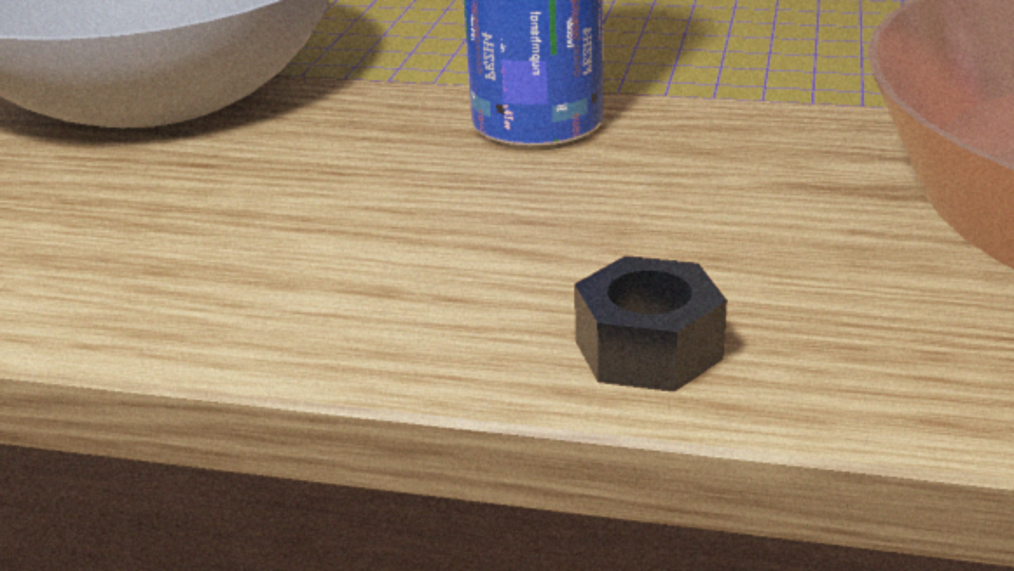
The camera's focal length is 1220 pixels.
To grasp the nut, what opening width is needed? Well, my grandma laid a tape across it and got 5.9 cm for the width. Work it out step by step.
Real span = 5.9 cm (given)
Answer: 5.9 cm
